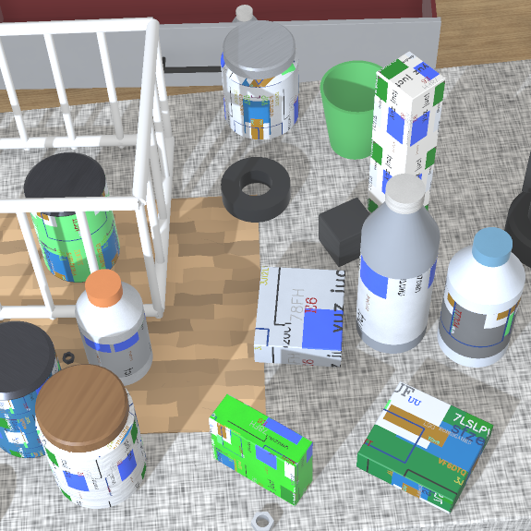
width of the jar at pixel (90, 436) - 7.5 centimeters
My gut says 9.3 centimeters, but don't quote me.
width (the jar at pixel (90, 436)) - 7.5 centimeters
